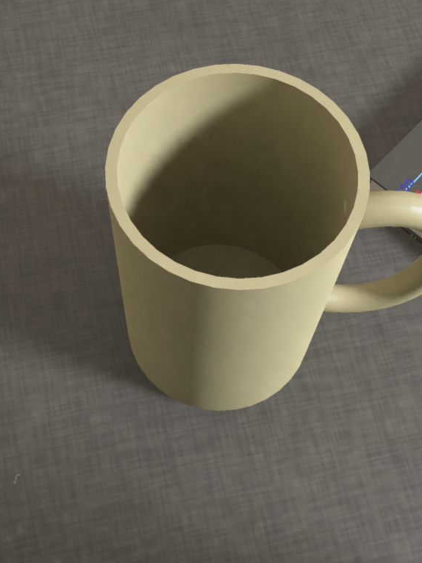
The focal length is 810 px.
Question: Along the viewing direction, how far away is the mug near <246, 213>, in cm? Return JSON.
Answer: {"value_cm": 29}

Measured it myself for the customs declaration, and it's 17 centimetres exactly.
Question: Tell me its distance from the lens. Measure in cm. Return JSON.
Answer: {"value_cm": 17}

